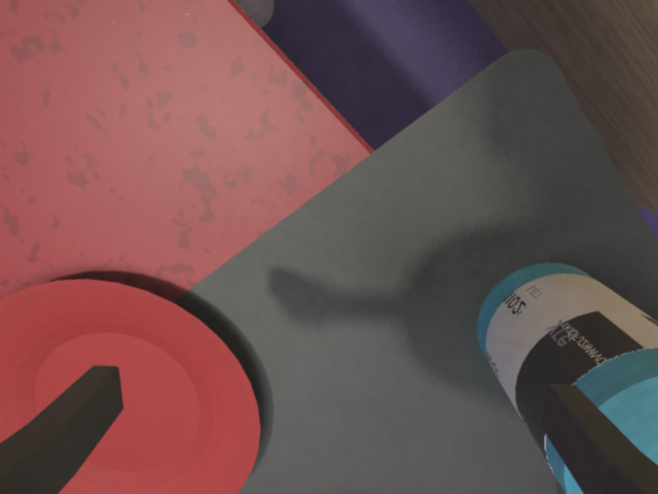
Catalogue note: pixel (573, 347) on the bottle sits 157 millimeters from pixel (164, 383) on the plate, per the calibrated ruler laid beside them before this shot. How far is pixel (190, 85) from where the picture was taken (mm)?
About 161 millimeters
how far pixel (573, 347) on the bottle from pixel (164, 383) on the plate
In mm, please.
157 millimeters
